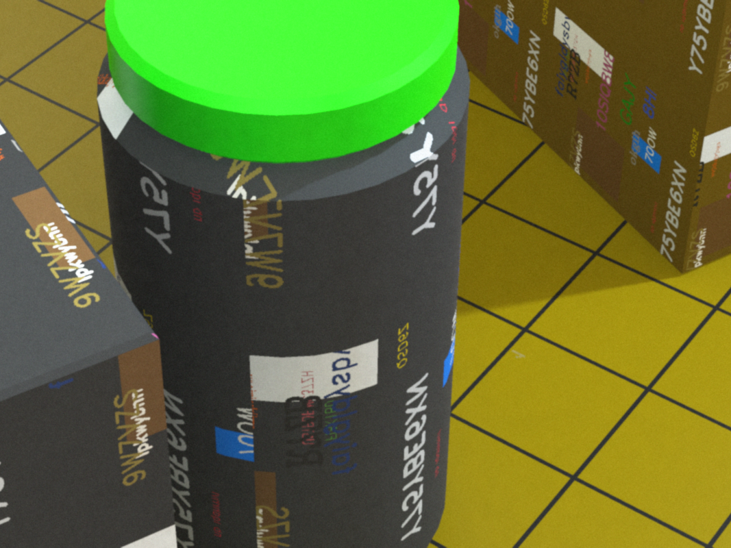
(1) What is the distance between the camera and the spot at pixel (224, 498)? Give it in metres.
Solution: 0.43 m
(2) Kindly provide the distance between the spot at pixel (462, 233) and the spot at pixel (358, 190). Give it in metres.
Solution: 0.19 m
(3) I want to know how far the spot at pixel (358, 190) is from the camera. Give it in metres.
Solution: 0.37 m
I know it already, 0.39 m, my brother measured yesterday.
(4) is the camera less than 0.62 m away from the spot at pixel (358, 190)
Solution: yes
